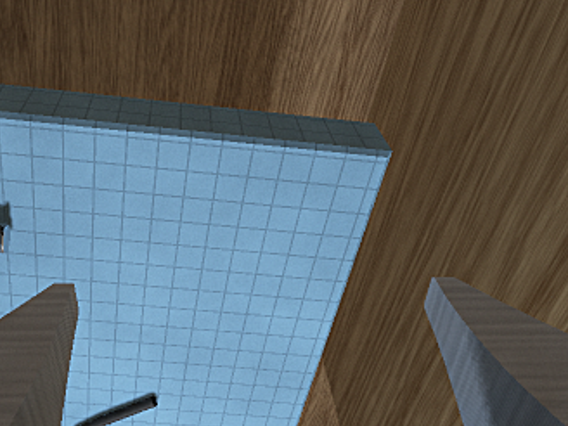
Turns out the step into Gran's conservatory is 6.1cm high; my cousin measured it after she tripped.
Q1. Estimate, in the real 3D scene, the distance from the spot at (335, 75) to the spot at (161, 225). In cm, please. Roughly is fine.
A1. Estimated: 99cm.

